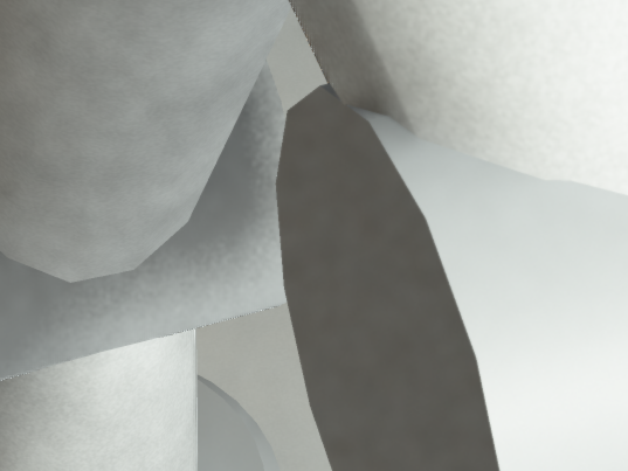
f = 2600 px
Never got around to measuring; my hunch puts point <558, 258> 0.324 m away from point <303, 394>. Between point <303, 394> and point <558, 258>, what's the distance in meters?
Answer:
About 0.357m, straight-line.
